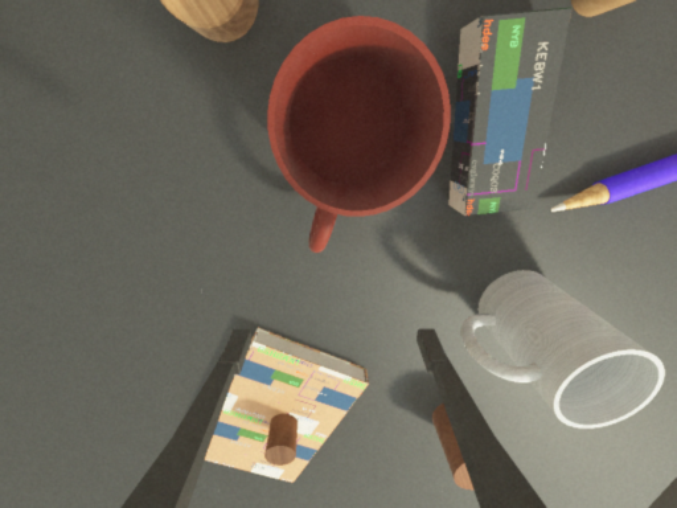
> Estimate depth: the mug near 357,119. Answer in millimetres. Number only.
207
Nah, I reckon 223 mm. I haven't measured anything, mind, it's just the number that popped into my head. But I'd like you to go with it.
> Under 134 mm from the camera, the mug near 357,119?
no
